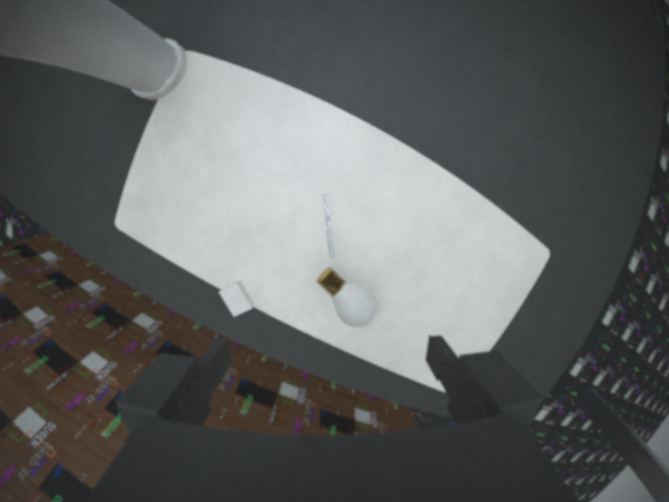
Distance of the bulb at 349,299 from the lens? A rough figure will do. 0.33 m
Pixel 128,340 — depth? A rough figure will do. 0.62 m
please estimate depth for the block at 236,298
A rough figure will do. 0.37 m
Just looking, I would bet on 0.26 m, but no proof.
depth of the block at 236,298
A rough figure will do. 0.37 m
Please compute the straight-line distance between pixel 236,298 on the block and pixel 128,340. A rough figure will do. 0.52 m
